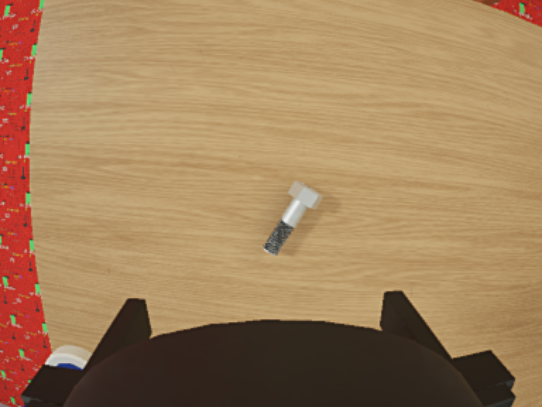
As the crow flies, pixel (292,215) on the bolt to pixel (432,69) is 19.3 centimetres.
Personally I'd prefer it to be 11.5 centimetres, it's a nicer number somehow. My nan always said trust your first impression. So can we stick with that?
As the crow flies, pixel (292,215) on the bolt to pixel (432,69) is 19.3 centimetres.
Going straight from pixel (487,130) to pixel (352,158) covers 15.2 centimetres.
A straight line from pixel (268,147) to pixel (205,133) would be 5.8 centimetres long.
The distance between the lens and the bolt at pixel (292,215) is 29.9 centimetres.
